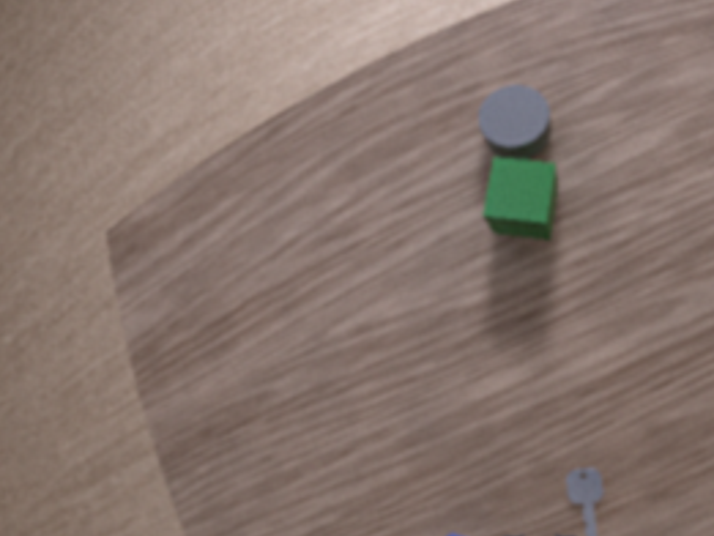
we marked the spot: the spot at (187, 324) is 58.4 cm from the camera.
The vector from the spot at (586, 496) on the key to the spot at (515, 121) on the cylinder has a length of 31.4 cm.
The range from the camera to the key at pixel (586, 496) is 39.7 cm.
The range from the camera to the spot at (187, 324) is 58.4 cm.
